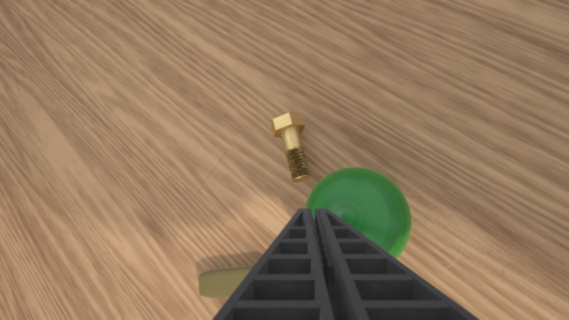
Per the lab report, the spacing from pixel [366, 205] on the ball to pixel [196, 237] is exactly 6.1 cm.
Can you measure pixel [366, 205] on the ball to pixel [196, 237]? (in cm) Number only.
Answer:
6.1
